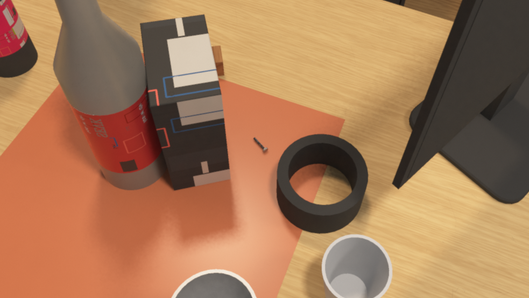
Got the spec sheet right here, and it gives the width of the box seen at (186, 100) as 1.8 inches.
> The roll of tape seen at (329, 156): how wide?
Approx. 2.8 inches.
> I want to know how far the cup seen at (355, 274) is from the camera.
Approx. 16.5 inches.
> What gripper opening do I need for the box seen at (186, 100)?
1.8 inches.
